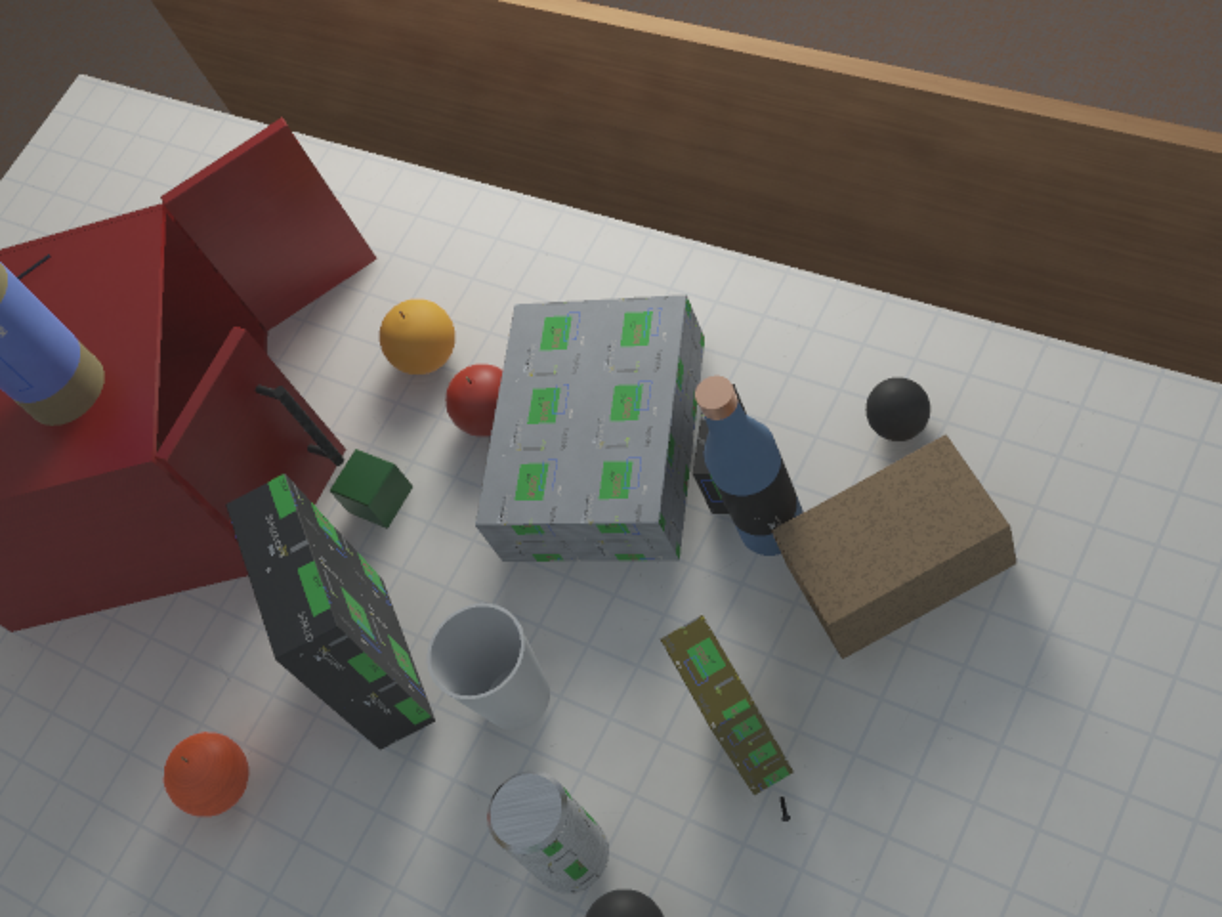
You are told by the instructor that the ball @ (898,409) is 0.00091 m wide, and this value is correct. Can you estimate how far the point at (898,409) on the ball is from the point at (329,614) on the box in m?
Somewhere around 0.51 m.
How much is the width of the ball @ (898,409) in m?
Roughly 0.05 m. The 0.00091 m figure must have the wrong number or unit.
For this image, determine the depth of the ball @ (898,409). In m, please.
The ball @ (898,409) sits about 1.46 m away.
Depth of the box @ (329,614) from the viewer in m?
It's roughly 1.33 m from the lens.
